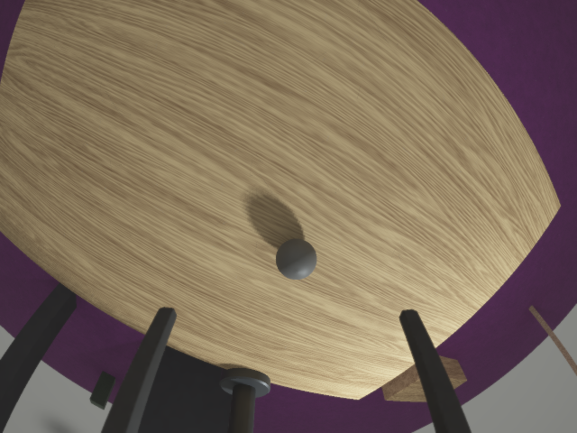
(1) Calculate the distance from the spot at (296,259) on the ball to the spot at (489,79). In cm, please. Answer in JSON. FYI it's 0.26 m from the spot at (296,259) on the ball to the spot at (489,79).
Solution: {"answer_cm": 26}
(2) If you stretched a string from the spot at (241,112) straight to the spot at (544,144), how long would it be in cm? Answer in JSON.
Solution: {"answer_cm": 169.5}
